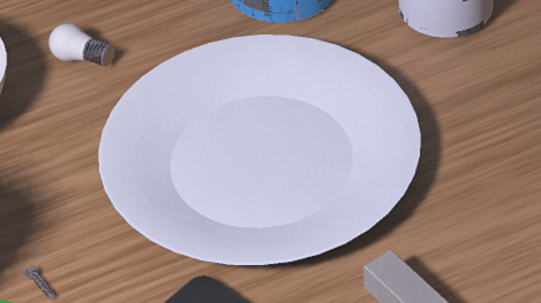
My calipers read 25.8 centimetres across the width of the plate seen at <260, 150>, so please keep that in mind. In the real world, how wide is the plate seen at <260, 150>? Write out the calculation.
Actual span = 25.8 cm (as stated)
Answer: 25.8 cm
